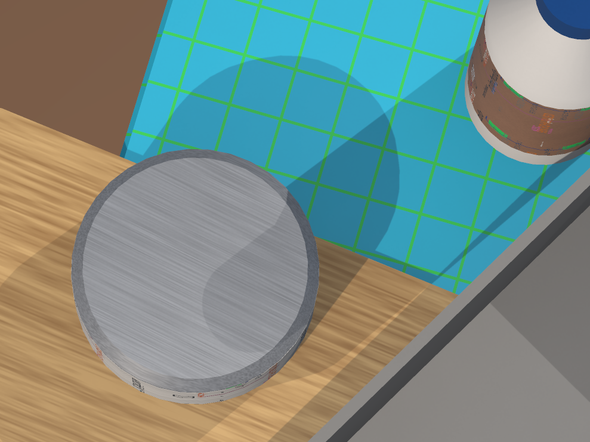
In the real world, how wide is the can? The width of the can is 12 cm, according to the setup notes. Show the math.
Real span = 12.0 cm (as stated)
No estimate is needed, so the answer is 12.0 cm.
